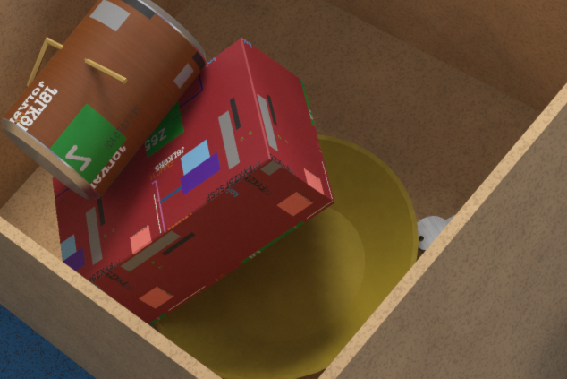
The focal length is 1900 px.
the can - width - 72 millimeters.
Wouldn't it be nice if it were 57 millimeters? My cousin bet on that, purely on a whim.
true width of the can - 72 millimeters.
